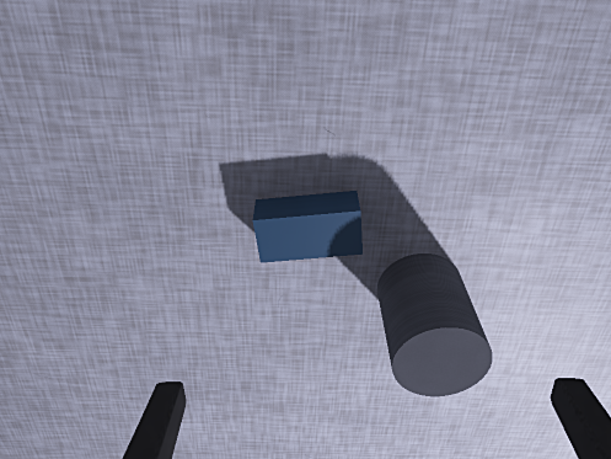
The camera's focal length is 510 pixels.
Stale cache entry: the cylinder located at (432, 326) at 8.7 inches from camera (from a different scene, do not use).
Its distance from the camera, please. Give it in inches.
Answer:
around 10.1 inches
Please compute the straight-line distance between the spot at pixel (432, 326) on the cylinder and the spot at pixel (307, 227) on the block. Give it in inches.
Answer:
around 3.1 inches
